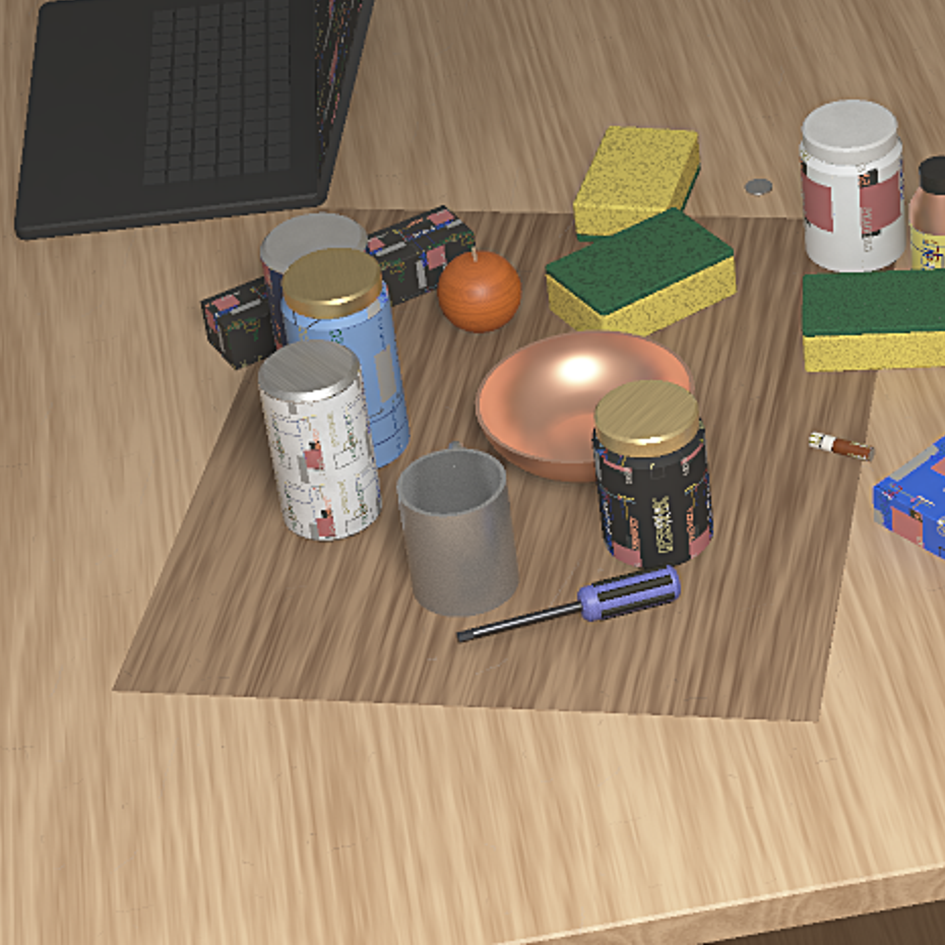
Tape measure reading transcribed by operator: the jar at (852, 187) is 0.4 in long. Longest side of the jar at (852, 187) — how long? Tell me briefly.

That 0.4 in doesn't fit this picture. I'd estimate 0.4 feet.

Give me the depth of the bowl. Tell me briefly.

It's roughly 7.6 feet from the lens.

